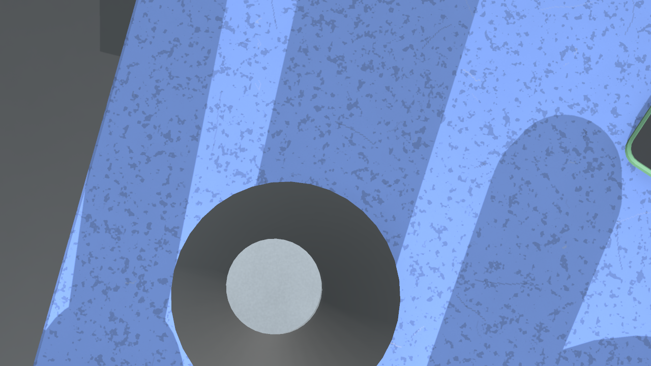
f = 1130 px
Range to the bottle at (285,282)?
It's about 357 millimetres away.
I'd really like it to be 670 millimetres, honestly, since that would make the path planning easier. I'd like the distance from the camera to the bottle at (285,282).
It's about 357 millimetres away.
